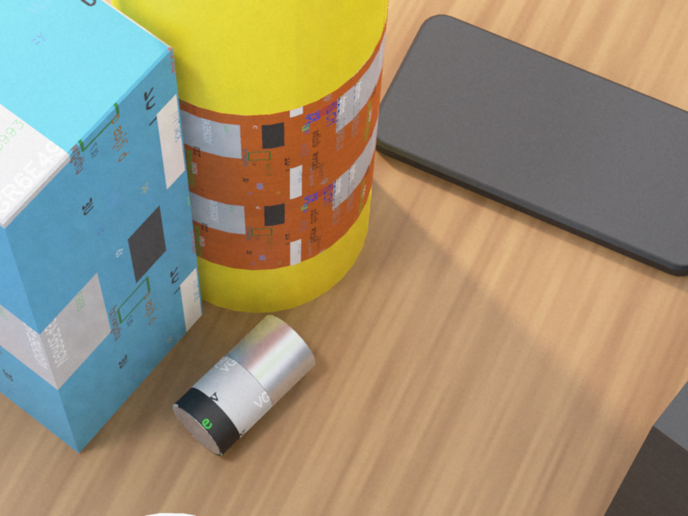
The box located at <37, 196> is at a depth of 0.5 metres.
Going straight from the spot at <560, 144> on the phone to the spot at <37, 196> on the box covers 0.281 metres.
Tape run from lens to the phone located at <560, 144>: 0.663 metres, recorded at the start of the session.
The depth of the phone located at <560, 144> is 0.663 metres.
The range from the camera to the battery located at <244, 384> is 0.603 metres.
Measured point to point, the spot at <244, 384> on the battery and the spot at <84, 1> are 0.169 metres apart.
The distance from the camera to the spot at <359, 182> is 0.589 metres.
